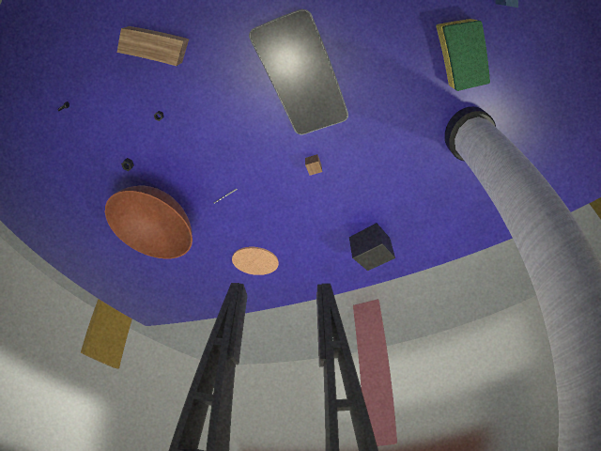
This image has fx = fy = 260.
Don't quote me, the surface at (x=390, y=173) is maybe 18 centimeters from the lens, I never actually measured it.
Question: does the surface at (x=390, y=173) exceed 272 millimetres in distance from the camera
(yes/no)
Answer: Yes.

